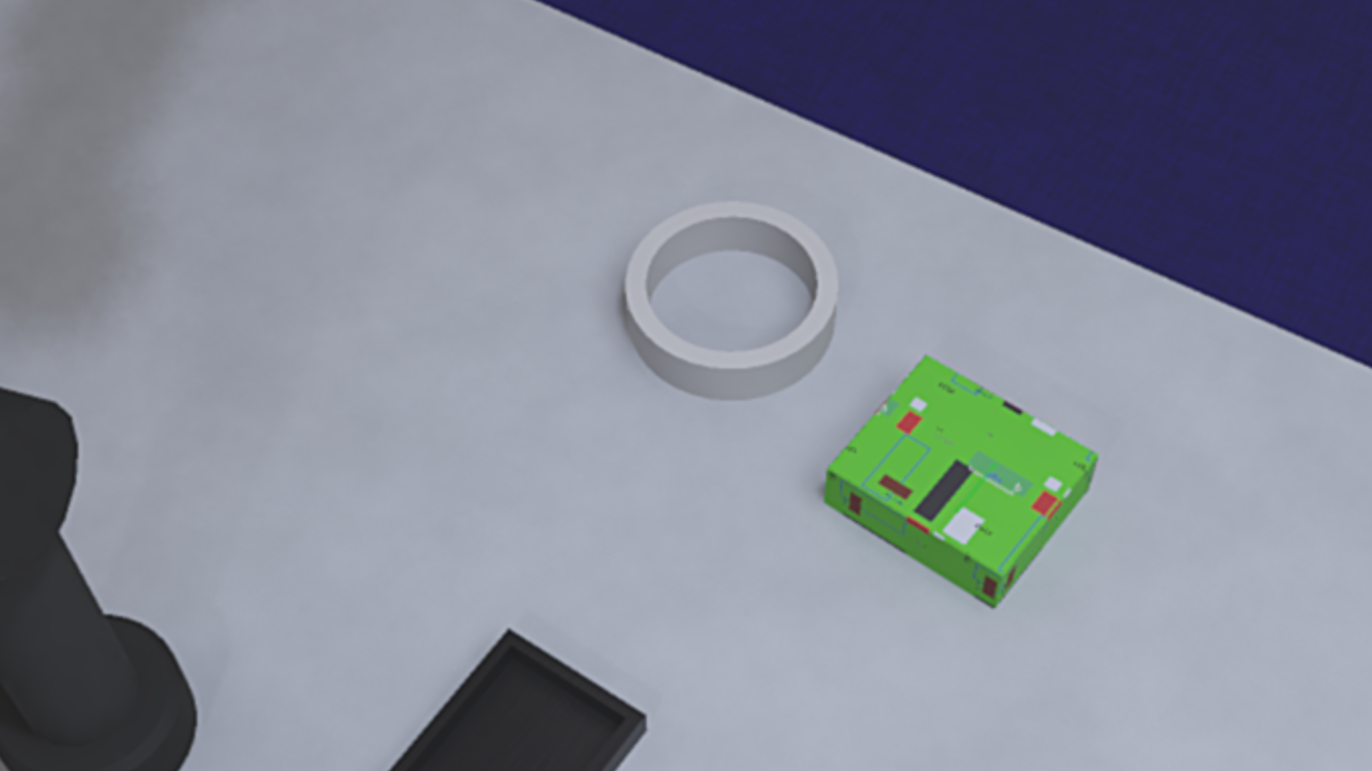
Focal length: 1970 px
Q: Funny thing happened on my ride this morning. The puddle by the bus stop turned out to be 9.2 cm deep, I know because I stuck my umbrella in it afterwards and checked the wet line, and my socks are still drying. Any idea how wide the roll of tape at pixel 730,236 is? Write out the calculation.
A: Distance ≈ 86.6 cm
Opposite edges: (627, 300), (835, 300)
Size in the image = 835 − 627 = 208 px
Actual size = distance × size in the image ÷ focal length = 86.6 × 208 ÷ 1970 = 9.1 cm
